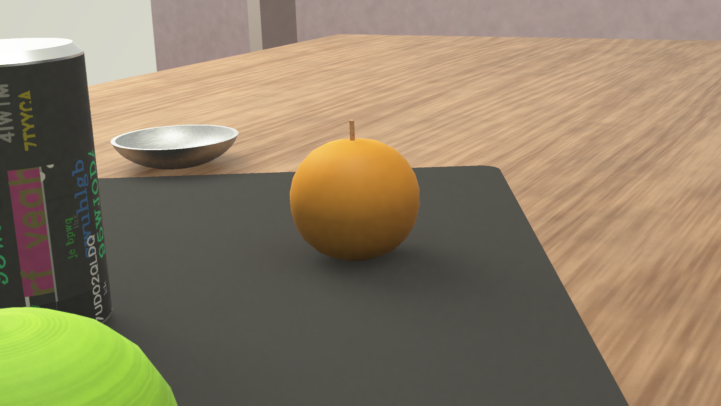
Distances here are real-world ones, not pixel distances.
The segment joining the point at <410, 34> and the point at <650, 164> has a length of 381.9 centimetres.
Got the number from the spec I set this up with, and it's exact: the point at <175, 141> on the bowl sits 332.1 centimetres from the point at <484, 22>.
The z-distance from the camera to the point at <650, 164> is 64.7 centimetres.
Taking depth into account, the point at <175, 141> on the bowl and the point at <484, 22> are 332.1 centimetres apart.
